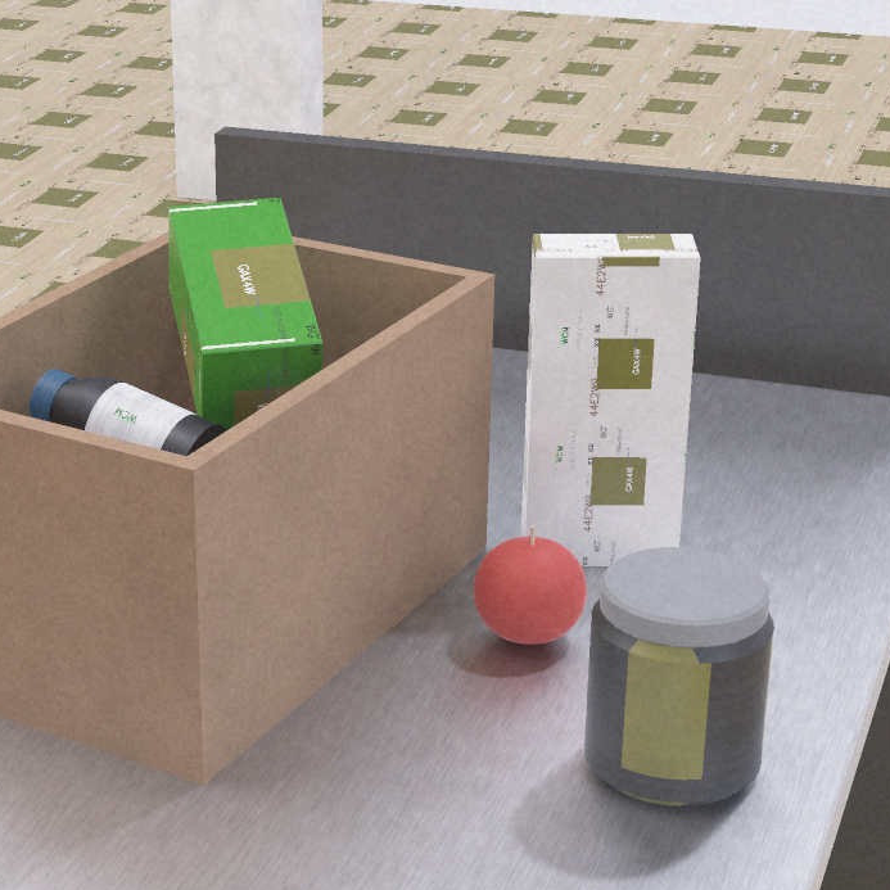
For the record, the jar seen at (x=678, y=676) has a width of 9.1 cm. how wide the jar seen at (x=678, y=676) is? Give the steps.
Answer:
Actual size = 9.1 cm, as given
There's nothing to calculate: the width is 9.1 cm.
